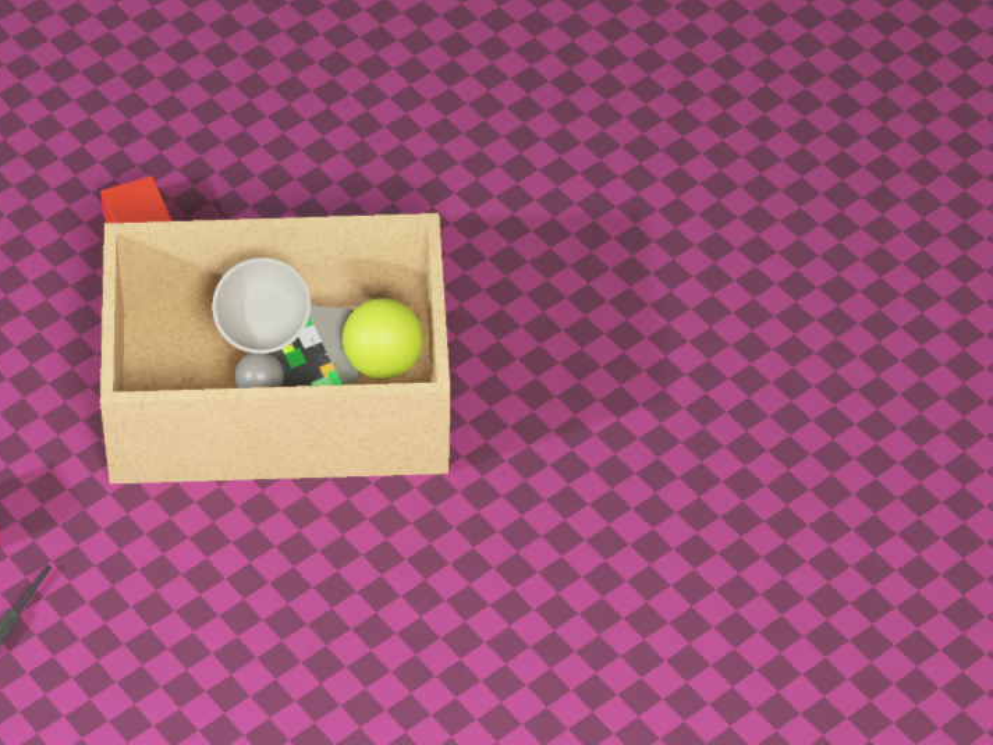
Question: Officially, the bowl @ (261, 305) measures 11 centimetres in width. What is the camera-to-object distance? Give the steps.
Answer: Actual size ≈ 11.0 cm, as given
Opposite edges: (213, 305), (309, 305)
Size in pixels = 309 − 213 = 96 px
Focal length ≈ 3270 px
Depth = focal length × actual size ÷ size in pixels = 3270 × 11.0 ÷ 96 = 374.7 cm
